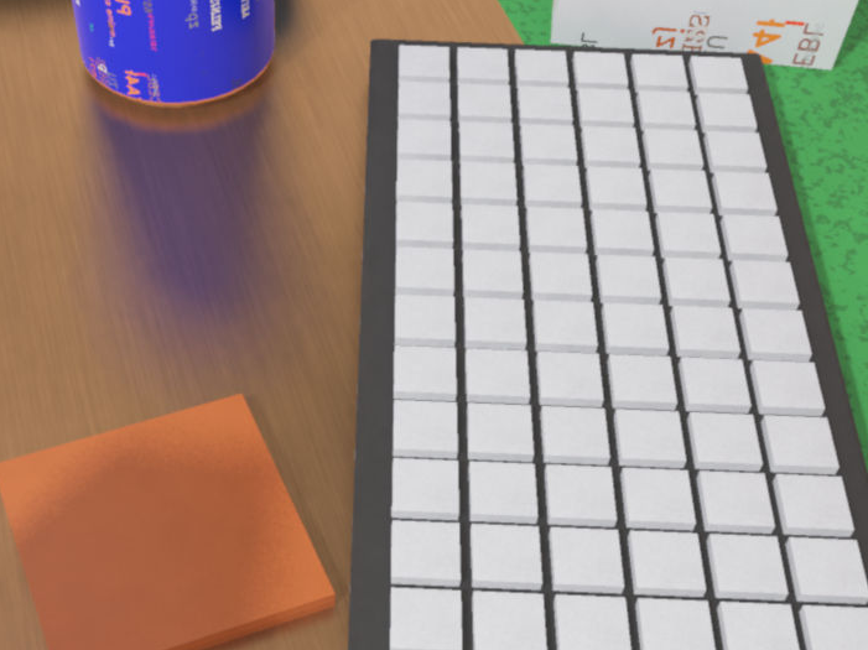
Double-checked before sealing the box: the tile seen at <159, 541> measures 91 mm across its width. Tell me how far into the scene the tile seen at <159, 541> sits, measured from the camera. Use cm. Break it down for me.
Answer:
True size: about 9.1 cm, as given
Endpoints: (27, 580), (287, 494)
Apparent size = sqrt((287 - 27)^2 + (580 - 494)^2) = 274 px
Focal length: about 1280 px
Depth = focal length * true size / apparent size = 1280 * 9.1 / 274 = 42.5 cm
